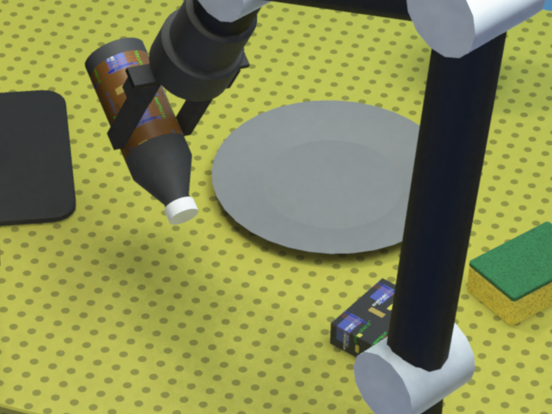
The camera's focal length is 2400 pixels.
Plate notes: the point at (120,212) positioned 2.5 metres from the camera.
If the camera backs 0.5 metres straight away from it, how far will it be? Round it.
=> That comes to 3 metres.
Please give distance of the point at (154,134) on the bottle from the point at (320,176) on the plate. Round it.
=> From the point at (154,134) on the bottle to the point at (320,176) on the plate it is 0.3 metres.
